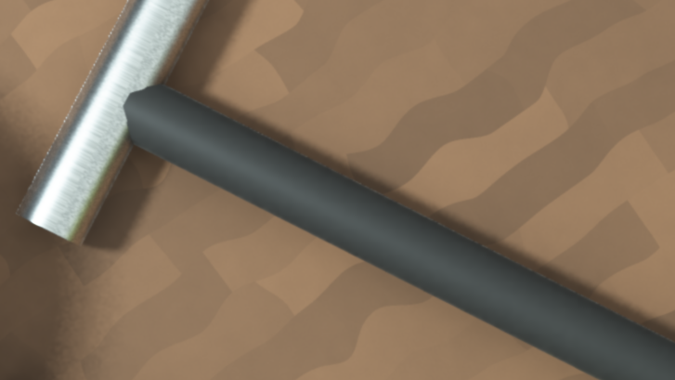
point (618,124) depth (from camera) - 70.7 cm
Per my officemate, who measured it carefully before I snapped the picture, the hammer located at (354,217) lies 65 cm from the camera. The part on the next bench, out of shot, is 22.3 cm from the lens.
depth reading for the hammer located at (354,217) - 65 cm
